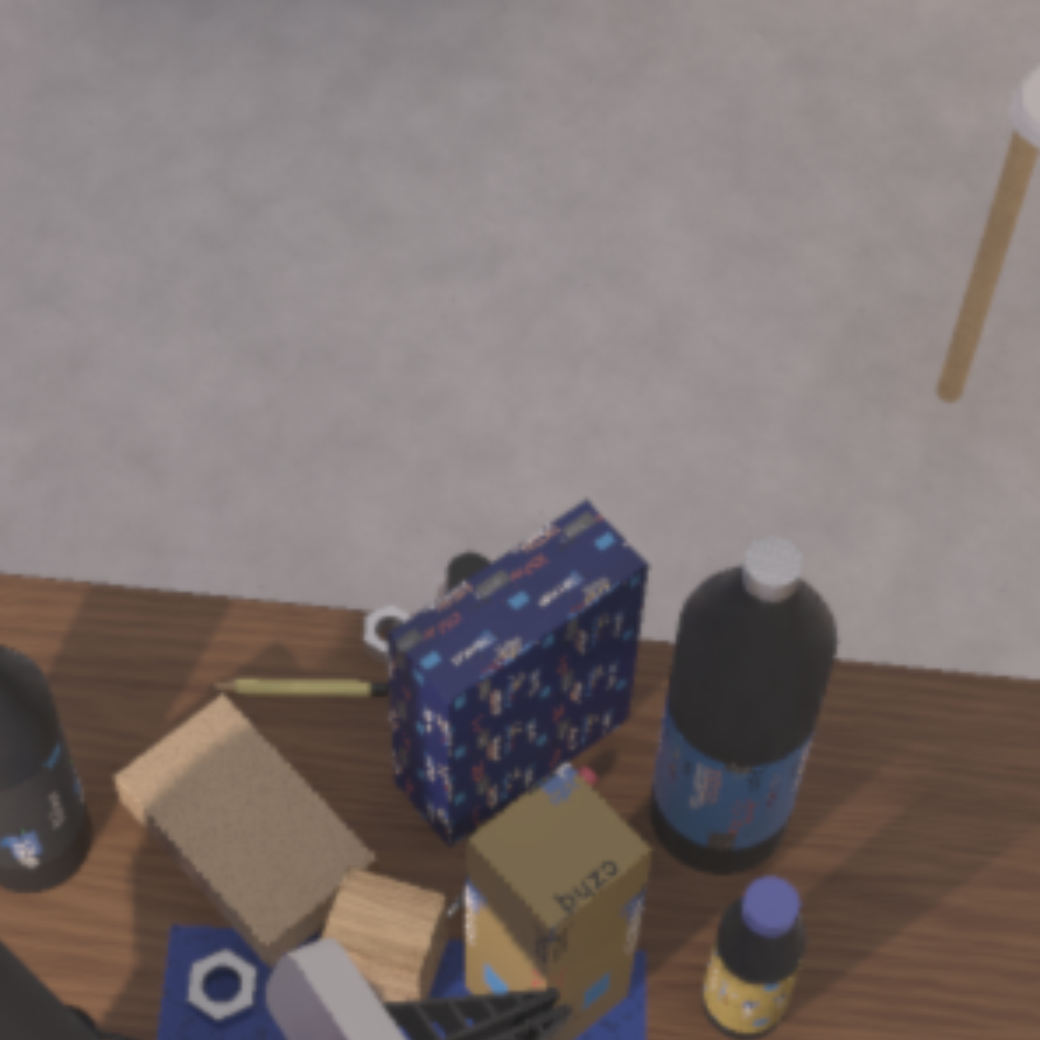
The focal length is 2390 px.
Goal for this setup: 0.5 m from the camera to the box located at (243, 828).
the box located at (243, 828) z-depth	1.5 m.
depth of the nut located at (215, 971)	1.5 m.
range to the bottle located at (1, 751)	1.3 m.
